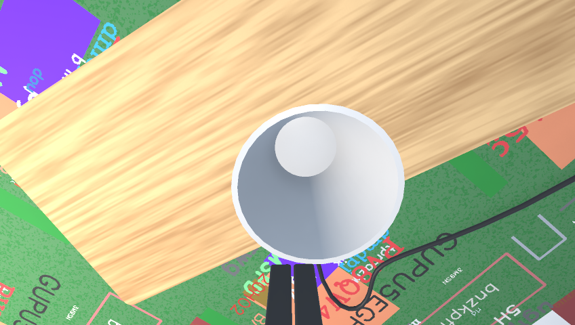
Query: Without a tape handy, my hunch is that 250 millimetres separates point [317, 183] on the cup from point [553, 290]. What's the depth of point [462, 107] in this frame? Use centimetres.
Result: 20.2 centimetres
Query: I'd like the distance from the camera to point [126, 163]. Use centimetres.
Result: 21.9 centimetres
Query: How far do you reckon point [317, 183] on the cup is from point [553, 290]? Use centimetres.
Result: 28.6 centimetres
